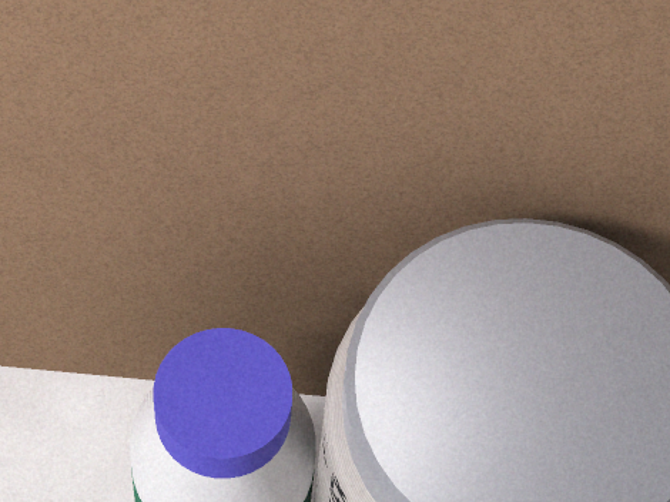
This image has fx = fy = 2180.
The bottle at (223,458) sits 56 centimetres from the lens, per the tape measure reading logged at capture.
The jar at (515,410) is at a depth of 54 centimetres.
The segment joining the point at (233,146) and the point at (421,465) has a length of 9 centimetres.
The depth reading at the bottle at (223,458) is 56 centimetres.
